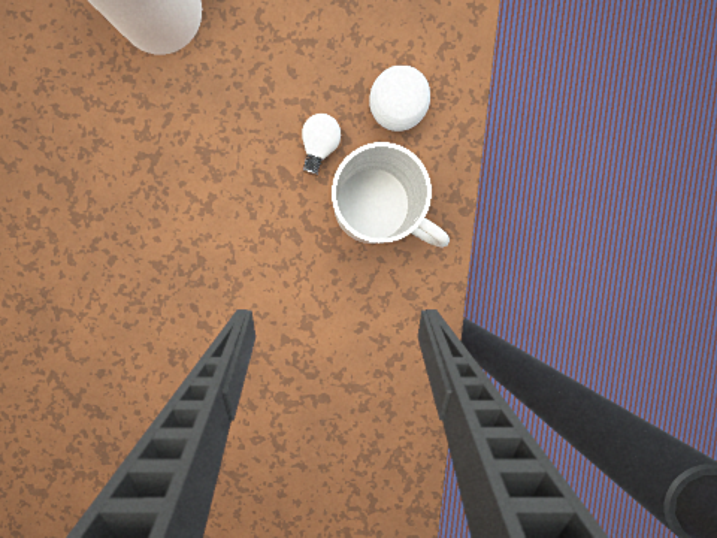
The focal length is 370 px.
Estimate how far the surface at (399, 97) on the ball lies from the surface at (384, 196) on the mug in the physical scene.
About 94 millimeters.
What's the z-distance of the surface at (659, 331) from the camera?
About 1331 millimeters.
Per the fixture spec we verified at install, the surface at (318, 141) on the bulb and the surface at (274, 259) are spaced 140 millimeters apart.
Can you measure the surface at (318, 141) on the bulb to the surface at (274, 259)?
140 millimeters
